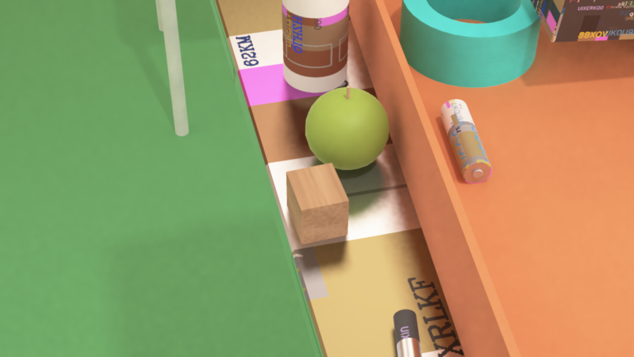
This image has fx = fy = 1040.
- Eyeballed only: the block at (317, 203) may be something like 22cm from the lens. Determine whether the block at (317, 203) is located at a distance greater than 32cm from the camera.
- yes
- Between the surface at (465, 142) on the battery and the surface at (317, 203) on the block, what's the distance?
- Straight line: 12.7cm.
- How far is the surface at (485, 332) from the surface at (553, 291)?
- Roughly 10.2cm in a straight line.
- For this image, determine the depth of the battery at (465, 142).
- Maybe 73.5cm.
